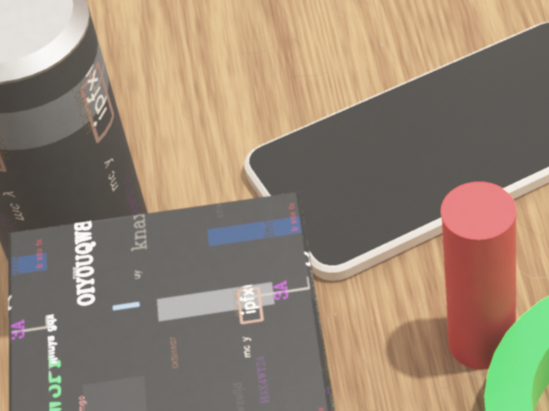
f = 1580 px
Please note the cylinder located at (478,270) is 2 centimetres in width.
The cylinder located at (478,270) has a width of 2 centimetres.
